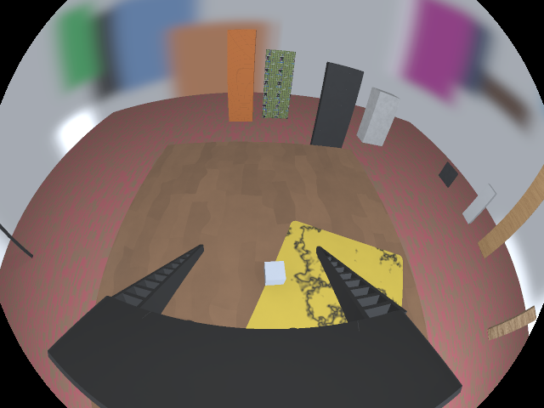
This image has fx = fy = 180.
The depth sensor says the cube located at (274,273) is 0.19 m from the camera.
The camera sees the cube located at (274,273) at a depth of 0.19 m.
